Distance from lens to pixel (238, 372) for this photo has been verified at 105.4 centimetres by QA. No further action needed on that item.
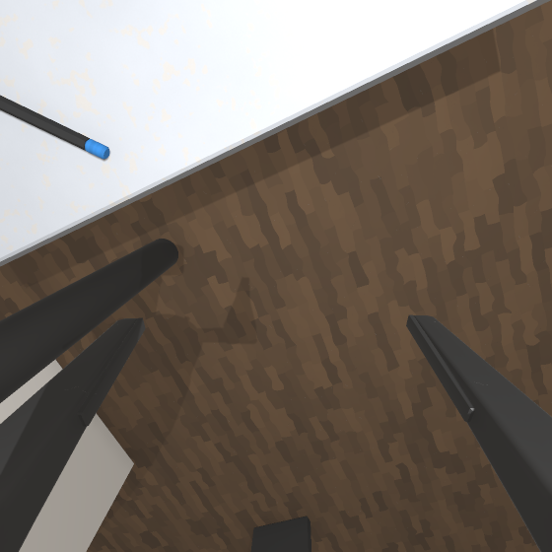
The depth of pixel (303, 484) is 121.3 centimetres.
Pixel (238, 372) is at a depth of 105.4 centimetres.
